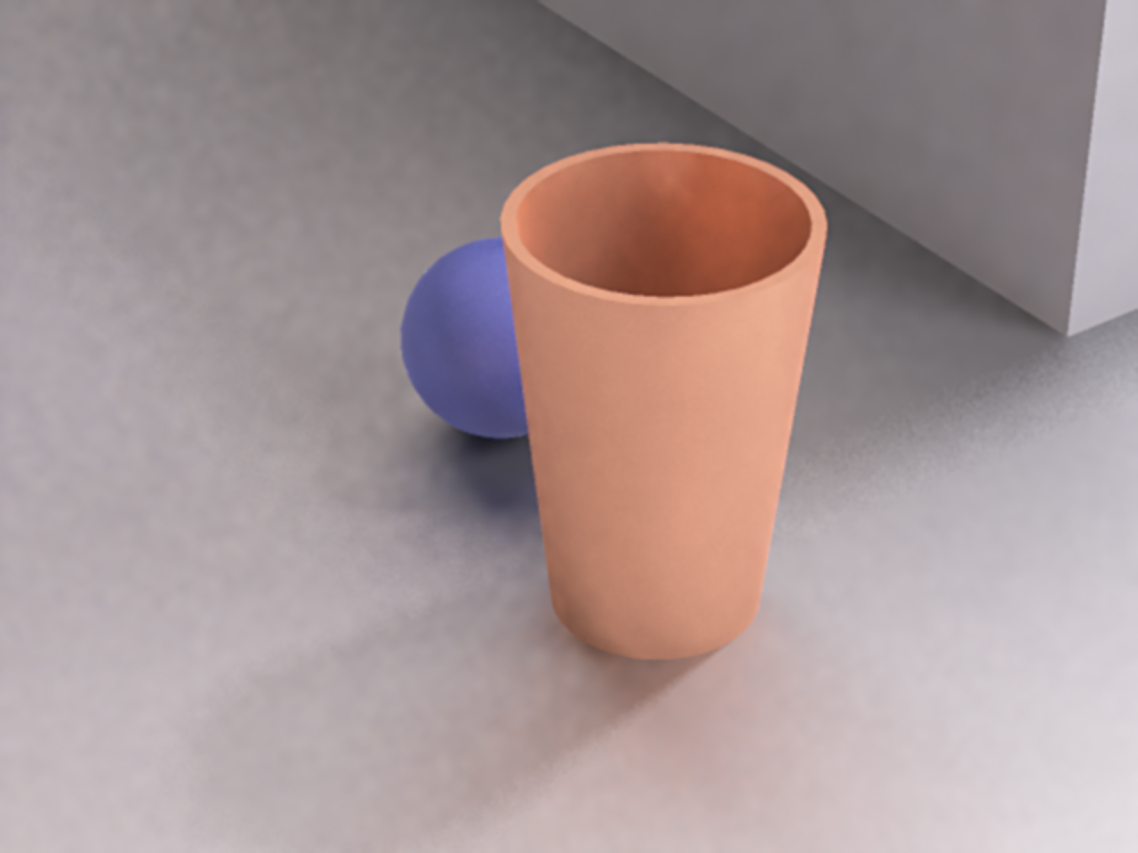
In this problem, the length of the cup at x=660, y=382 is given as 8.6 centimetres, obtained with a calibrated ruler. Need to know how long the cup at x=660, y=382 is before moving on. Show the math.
Physical span ≈ 8.6 cm (from the question)
There's nothing to calculate: the length is 8.6 cm.
